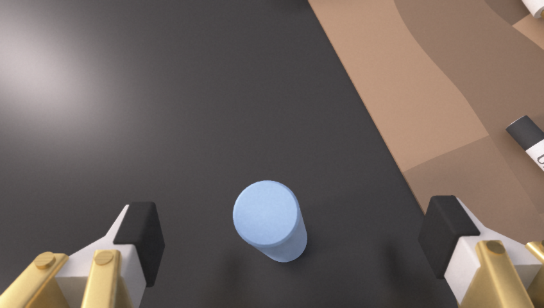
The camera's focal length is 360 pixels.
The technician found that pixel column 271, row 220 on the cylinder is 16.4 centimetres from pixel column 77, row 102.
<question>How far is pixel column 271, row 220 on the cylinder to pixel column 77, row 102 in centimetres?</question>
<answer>16.4 centimetres</answer>
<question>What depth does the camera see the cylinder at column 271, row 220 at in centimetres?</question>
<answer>11.8 centimetres</answer>
